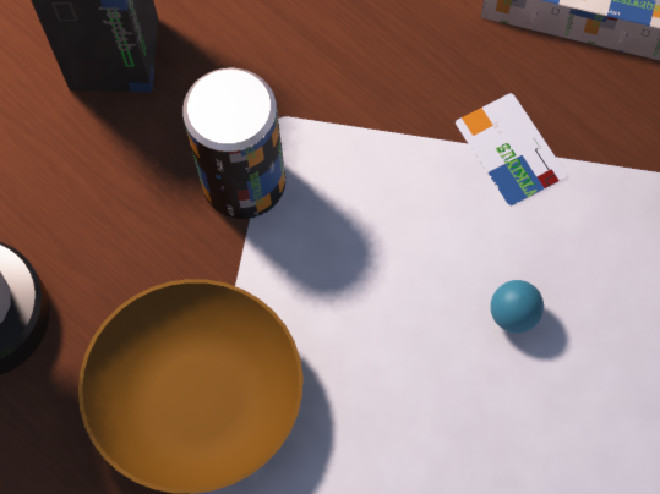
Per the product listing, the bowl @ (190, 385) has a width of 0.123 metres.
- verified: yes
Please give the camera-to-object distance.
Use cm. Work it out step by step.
Real size ≈ 12.3 cm (given)
Endpoints: (89, 436), (291, 336)
Apparent size = √((291 − 89)² + (436 − 336)²) = 225 px
Focal length ≈ 1280 px
Distance from the camera = focal length × real size / apparent size = 1280 × 12.3 / 225 = 70.0 cm
